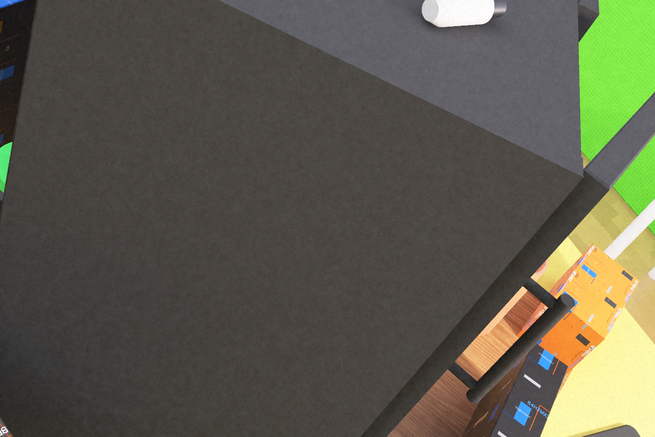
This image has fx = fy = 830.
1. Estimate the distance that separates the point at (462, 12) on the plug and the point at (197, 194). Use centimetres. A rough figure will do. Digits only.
15
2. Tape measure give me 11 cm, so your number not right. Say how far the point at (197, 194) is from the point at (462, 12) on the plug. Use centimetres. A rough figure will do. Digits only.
11
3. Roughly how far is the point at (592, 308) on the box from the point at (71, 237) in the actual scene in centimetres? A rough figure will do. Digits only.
44
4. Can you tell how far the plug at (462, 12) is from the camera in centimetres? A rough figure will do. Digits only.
28
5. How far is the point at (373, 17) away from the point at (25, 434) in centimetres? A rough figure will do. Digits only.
29
